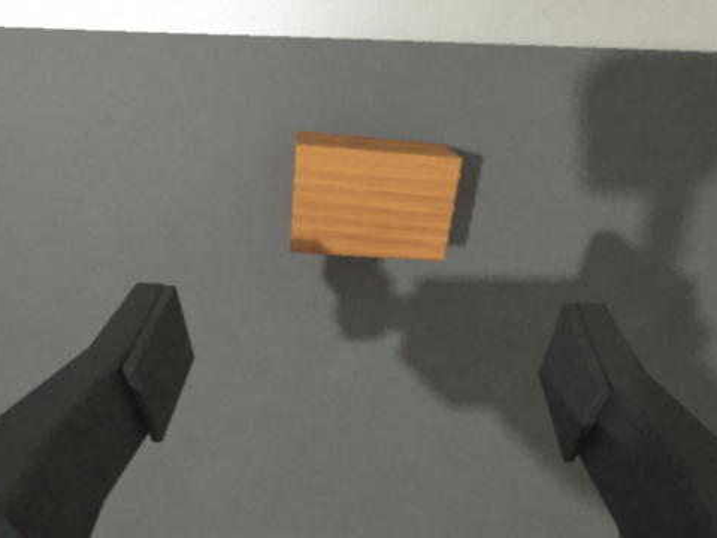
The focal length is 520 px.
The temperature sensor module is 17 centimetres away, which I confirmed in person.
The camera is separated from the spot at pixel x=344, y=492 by 24.9 centimetres.
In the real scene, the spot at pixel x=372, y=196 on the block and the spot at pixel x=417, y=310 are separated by 6.6 centimetres, point to point.
